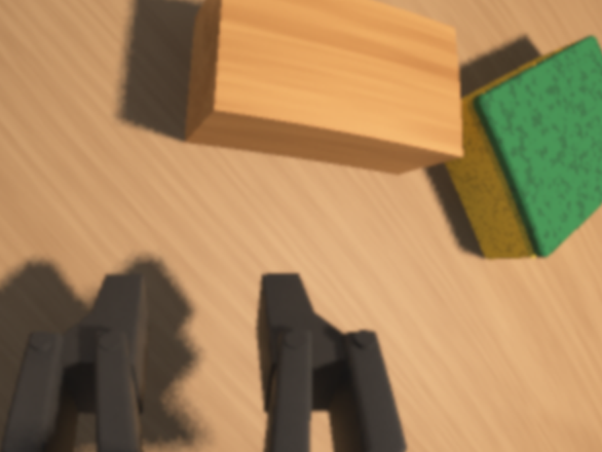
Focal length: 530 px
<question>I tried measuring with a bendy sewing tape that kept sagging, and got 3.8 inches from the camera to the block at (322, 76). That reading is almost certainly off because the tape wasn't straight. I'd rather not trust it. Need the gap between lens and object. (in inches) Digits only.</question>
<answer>5.8</answer>
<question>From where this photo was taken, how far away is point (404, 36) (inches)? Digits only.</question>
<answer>6.4</answer>
